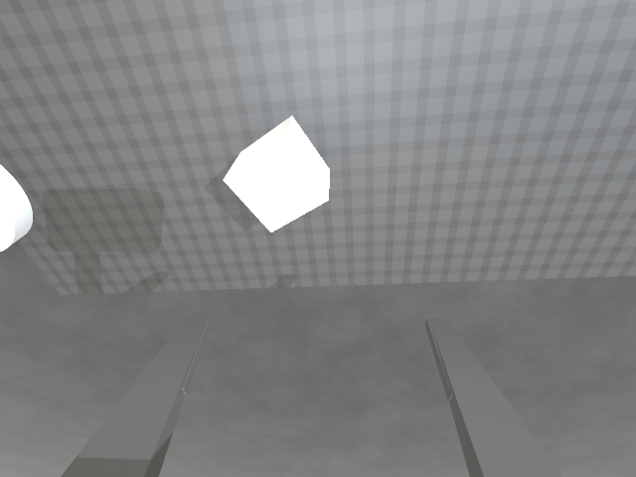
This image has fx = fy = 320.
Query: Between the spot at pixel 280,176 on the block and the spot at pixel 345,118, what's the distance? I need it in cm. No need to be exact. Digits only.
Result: 6
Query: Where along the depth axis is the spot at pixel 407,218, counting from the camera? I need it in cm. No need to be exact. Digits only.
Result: 23
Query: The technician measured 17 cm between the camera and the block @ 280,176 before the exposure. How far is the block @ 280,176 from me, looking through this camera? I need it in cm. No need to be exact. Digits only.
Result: 17
